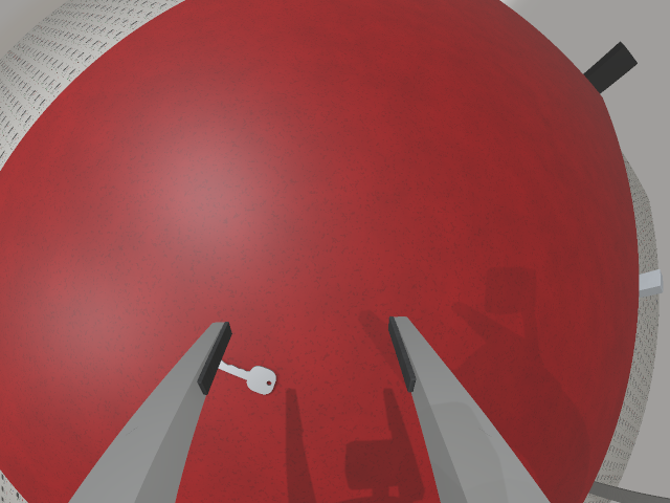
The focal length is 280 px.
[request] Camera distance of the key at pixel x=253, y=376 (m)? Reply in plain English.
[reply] 0.194 metres from the camera.
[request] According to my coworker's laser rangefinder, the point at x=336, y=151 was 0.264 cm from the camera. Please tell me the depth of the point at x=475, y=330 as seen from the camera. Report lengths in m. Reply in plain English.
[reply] Around 0.248 metres.
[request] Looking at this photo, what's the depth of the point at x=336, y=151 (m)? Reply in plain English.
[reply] It looks closer to 0.264 metres, so I'd double-check that 0.264 cm.
